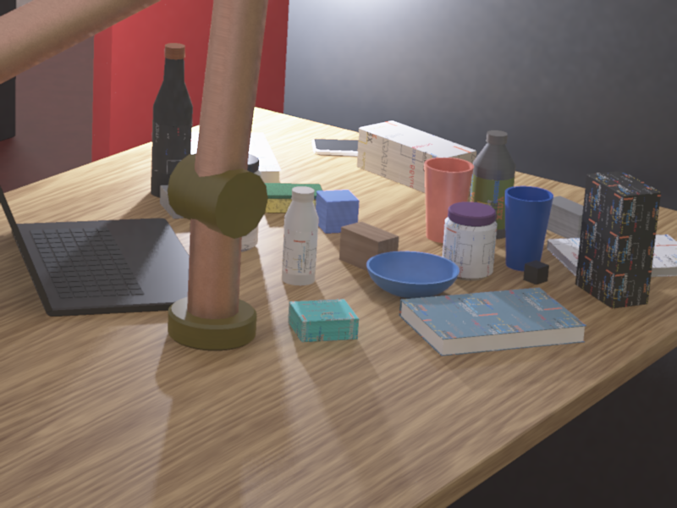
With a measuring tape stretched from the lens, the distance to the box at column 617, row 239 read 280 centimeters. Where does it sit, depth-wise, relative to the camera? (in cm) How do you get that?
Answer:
Distance ≈ 280.0 cm (given)
No estimate is needed, so the answer is 280.0 cm.
